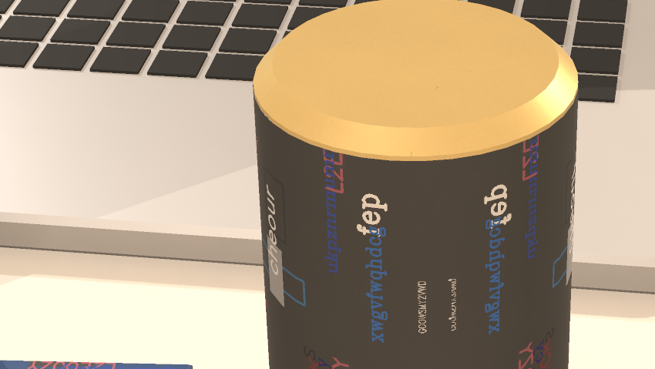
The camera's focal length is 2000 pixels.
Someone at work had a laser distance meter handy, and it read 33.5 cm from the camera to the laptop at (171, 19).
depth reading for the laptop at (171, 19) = 33.5 cm.
